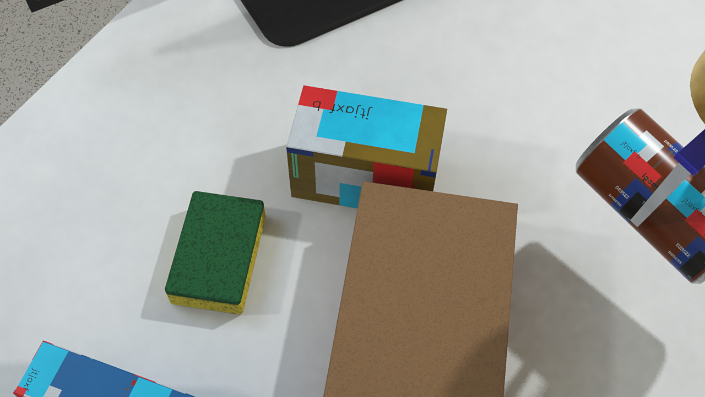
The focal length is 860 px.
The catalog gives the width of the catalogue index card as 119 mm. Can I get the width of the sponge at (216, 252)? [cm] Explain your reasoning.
Distance ≈ 70.1 cm
Opposite edges: (177, 243), (254, 261)
Size in the image = sqrt((254 - 177)^2 + (261 - 243)^2) = 79 px
Actual size = distance * size in the image / focal length = 70.1 * 79 / 860 = 6.4 cm
